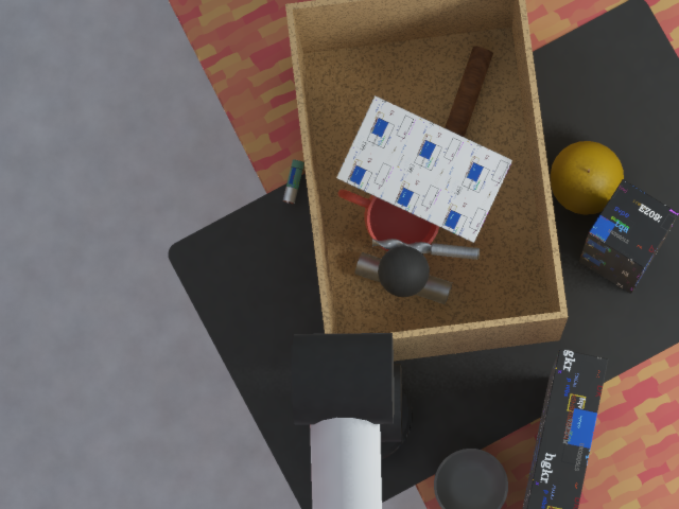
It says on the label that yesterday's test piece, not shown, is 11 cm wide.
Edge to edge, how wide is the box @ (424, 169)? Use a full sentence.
Edge to edge, the box @ (424, 169) spans 10 cm.
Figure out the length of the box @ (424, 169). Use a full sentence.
The overall length of the box @ (424, 169) works out to 17 cm.
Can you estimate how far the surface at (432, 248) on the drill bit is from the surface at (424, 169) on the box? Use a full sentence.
The direct distance between the surface at (424, 169) on the box and the surface at (432, 248) on the drill bit works out to 10 cm.
